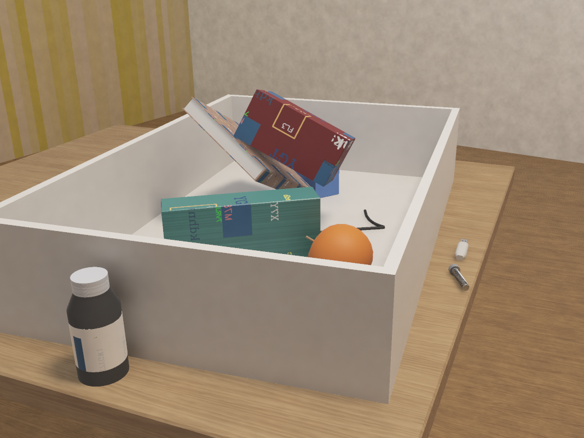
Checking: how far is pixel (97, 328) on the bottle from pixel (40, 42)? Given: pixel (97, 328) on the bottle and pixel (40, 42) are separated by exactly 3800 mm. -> 3800 mm
